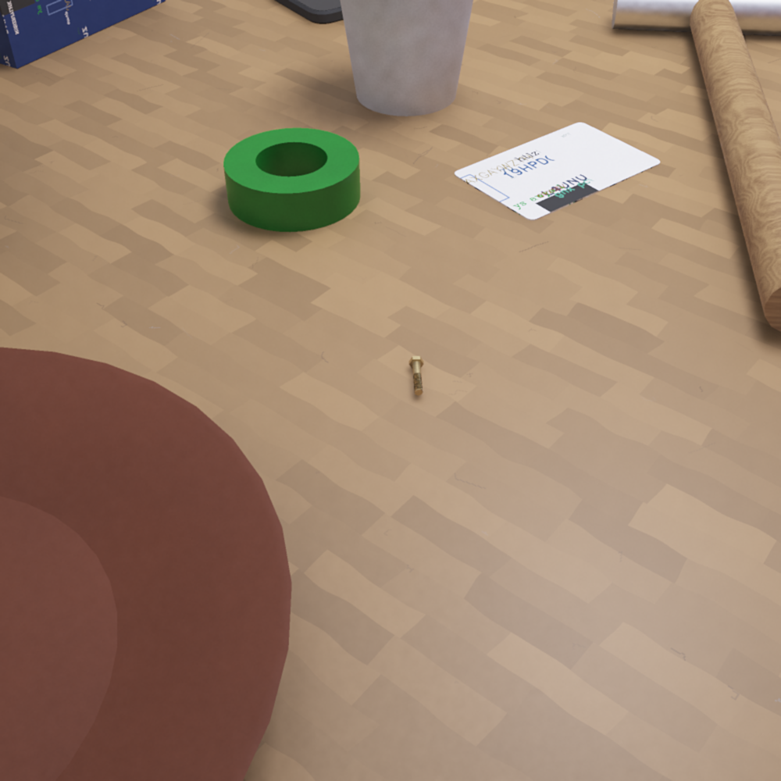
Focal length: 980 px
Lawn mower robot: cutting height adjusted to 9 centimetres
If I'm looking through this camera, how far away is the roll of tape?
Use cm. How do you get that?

True span ~ 5.8 cm
Edges: (225, 181), (359, 178)
Apparent span = sqrt((359 - 225)**2 + (181 - 178)**2) = 134 px
Depth = focal length * true span / apparent span = 980 * 5.8 / 134 = 42.4 cm
